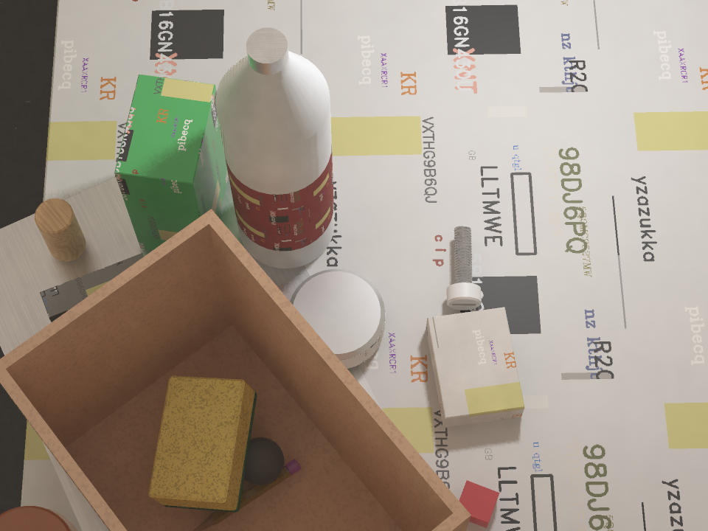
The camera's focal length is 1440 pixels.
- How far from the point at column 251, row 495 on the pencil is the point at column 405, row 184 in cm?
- approx. 32.7 cm
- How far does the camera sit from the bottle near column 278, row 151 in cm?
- approx. 109.3 cm
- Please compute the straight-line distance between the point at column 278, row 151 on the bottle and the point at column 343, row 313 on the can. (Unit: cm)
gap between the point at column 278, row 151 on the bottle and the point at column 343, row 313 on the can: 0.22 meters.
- 22 cm
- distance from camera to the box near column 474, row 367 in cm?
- approx. 130.9 cm
